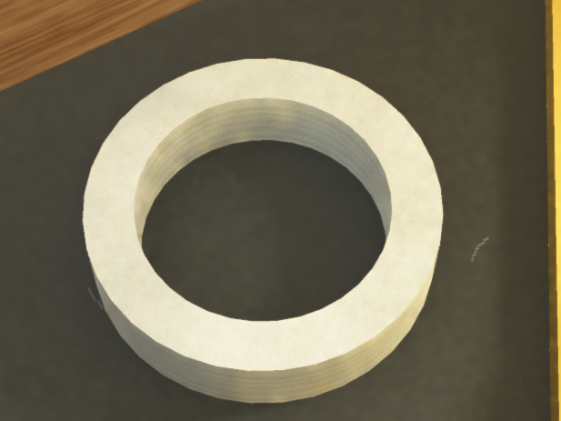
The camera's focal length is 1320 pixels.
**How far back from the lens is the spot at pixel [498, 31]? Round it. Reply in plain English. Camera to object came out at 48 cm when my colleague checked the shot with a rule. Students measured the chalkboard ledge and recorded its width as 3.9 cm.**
48 cm.

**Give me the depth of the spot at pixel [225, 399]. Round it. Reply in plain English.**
The depth is 41 cm.

